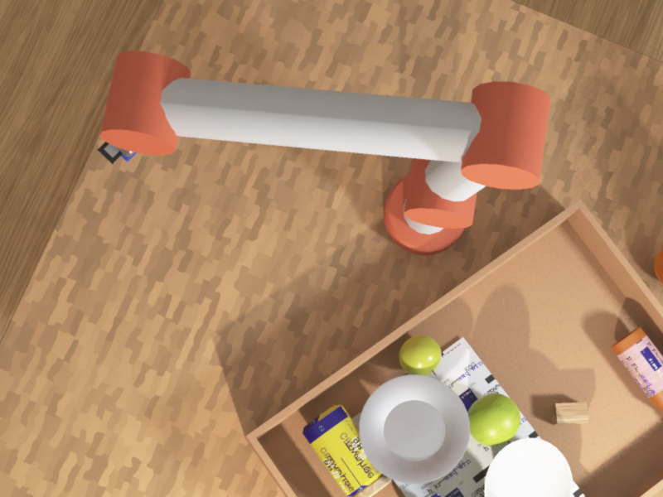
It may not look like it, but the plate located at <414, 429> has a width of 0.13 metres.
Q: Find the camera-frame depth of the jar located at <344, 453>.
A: 1.5 metres.
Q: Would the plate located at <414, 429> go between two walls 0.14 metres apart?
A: Yes.
